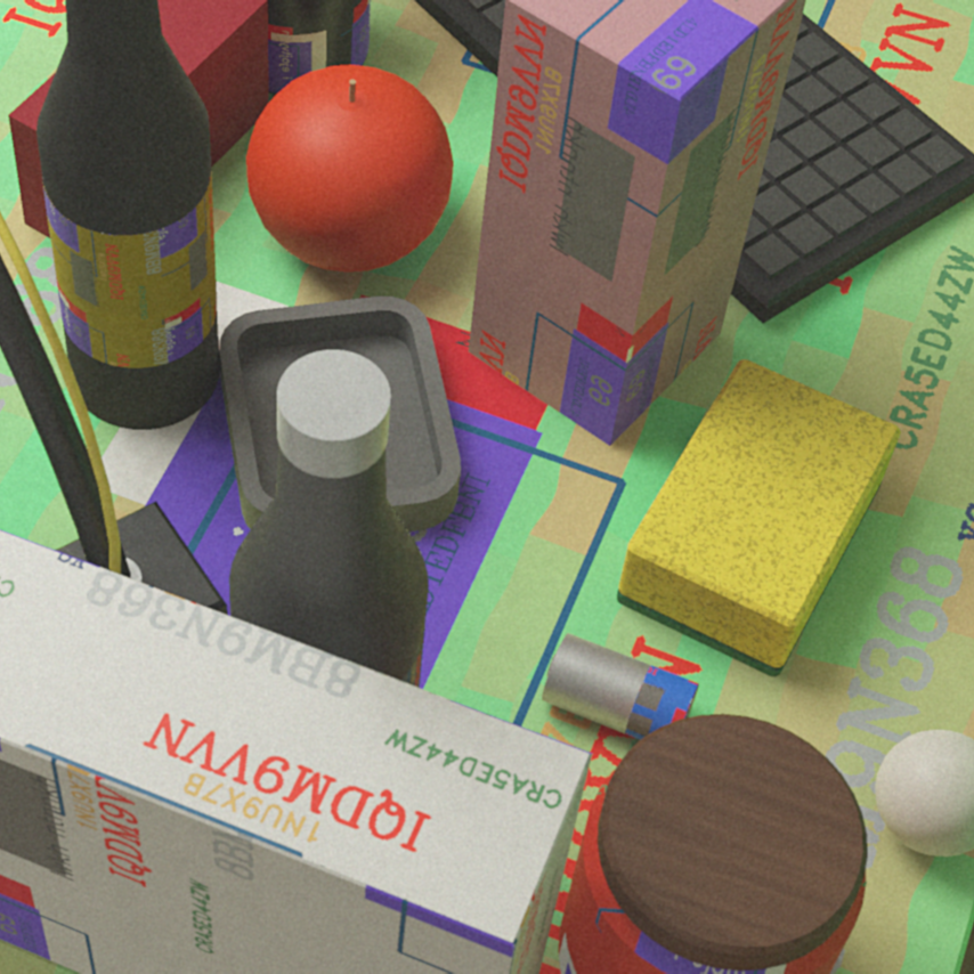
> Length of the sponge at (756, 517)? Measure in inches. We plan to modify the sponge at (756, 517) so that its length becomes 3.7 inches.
4.2
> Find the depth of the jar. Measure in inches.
25.3
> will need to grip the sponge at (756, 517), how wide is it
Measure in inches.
2.7
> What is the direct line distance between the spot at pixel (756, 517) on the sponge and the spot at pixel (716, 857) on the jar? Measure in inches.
7.1
